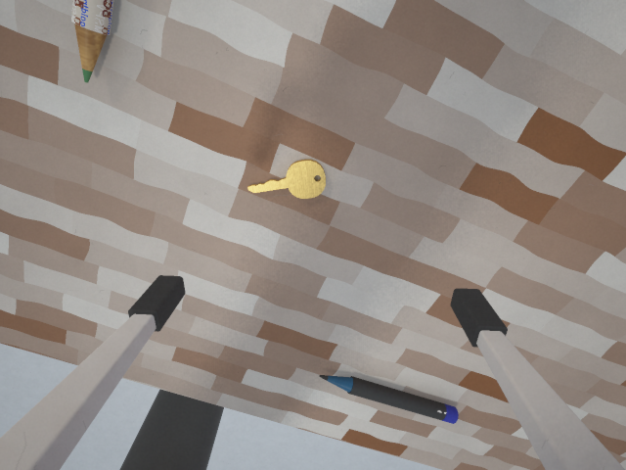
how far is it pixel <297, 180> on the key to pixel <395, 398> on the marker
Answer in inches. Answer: 7.7 in.
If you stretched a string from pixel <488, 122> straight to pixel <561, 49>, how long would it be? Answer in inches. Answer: 1.8 in.
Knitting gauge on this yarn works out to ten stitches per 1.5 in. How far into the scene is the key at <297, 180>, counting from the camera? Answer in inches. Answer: 7.8 in.
